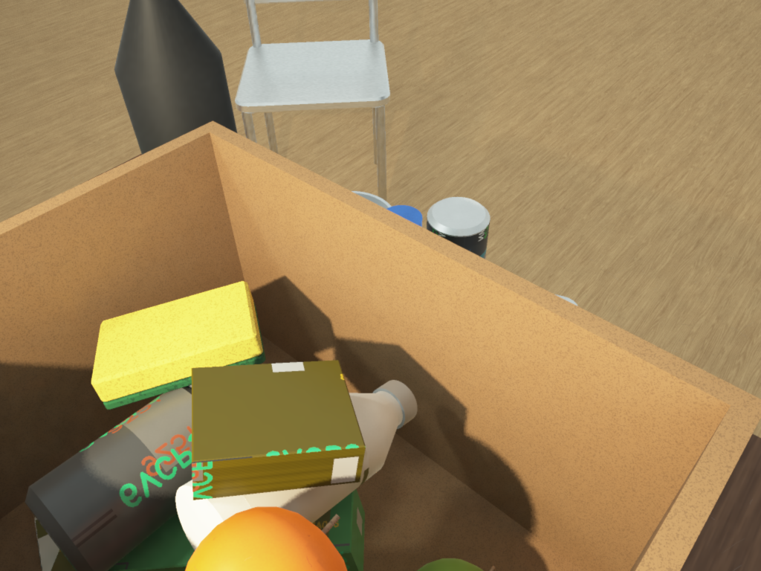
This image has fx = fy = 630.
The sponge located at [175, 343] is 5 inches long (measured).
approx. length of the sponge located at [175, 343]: 5 inches
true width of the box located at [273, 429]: 4 inches
